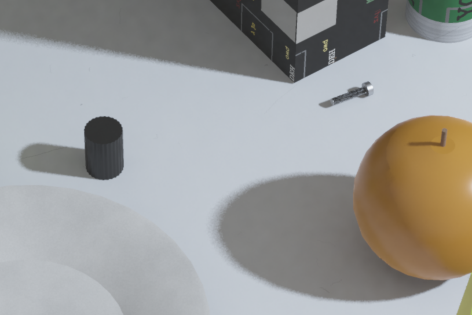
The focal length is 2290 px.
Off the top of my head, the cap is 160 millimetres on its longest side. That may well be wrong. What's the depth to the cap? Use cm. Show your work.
Actual size: about 3.2 cm
Endpoints: (103, 116), (104, 179)
Size in pixels = sqrt((104 - 103)^2 + (179 - 116)^2) = 63 px
Depth = focal length * actual size / size in pixels = 2290 * 3.2 / 63 = 116.3 cm
